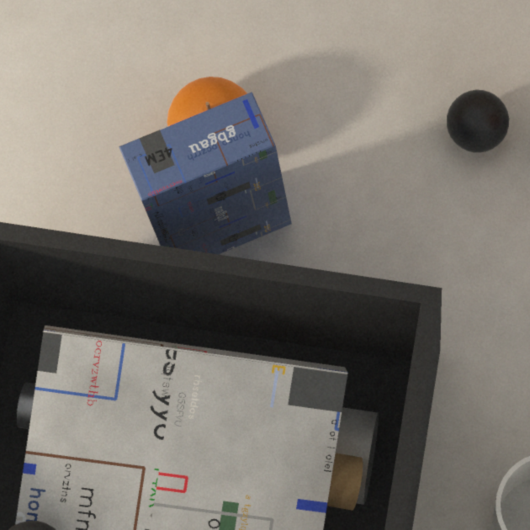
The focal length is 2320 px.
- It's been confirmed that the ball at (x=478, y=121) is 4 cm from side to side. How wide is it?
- 4 cm
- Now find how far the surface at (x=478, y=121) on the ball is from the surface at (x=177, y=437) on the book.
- Straight line: 30 cm.
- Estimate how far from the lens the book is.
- 136 cm from the camera.
